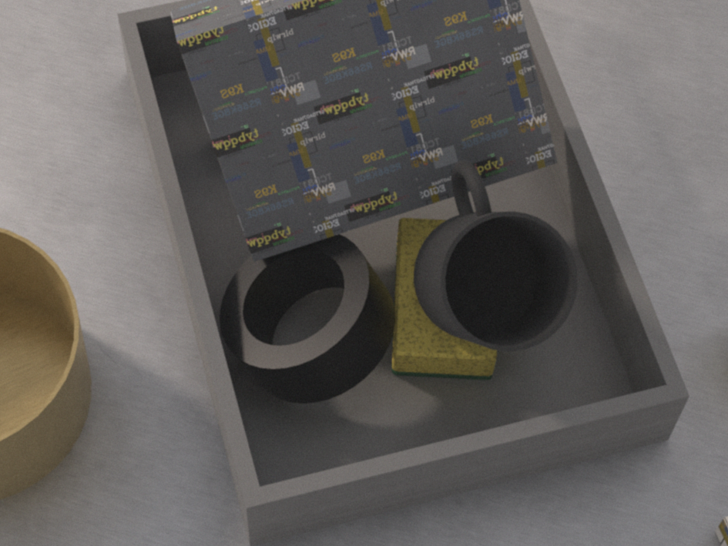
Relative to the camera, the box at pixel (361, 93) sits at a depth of 1113 millimeters.
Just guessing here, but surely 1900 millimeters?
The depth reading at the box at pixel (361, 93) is 1113 millimeters.
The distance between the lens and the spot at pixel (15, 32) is 1330 millimeters.
